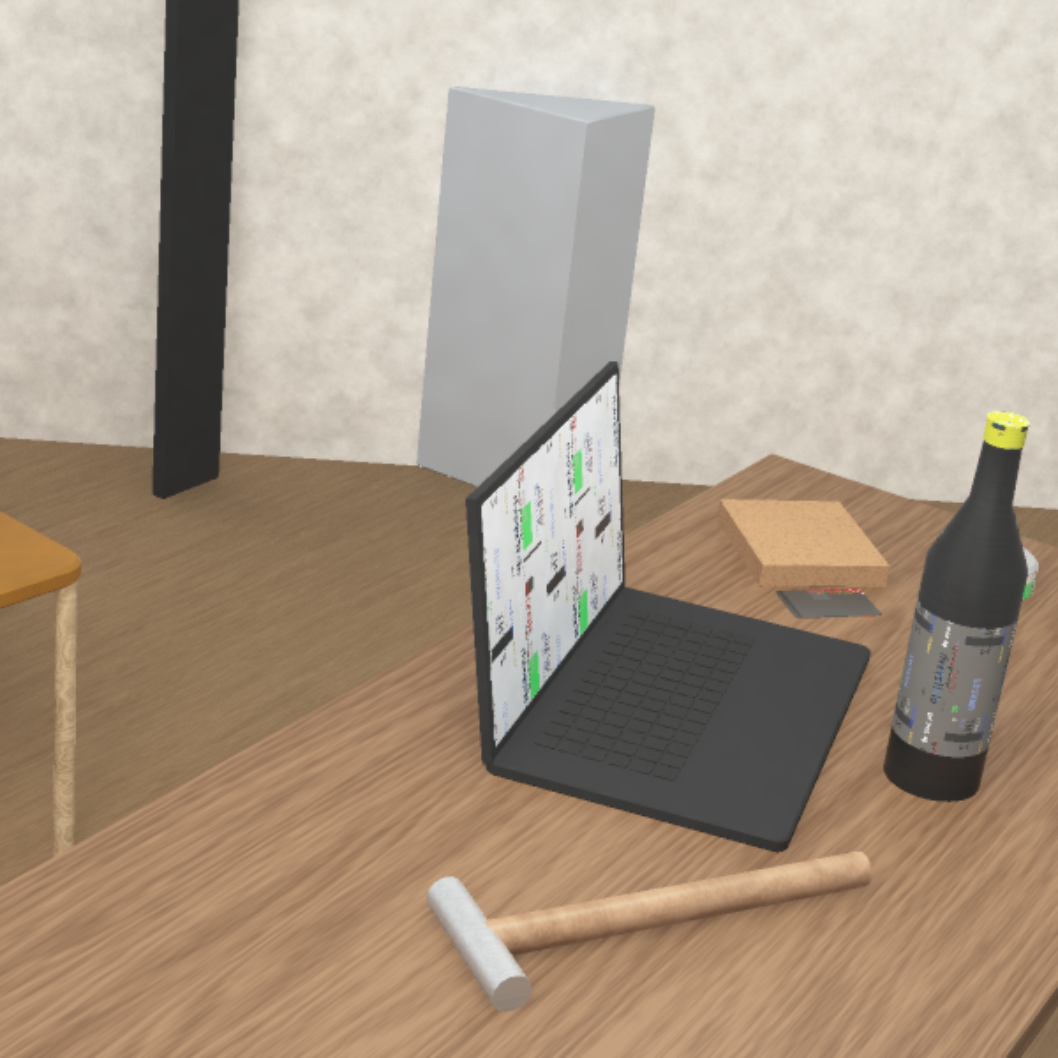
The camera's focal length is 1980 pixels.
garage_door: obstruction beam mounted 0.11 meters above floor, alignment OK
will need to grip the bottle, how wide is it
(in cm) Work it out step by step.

Depth ≈ 147.2 cm
Opposite edges: (919, 596), (1018, 616)
Span in pixels = sqrt((1018 - 919)^2 + (616 - 596)^2) = 101 px
Real span = depth * span in pixels / focal length = 147.2 * 101 / 1980 = 7.5 cm
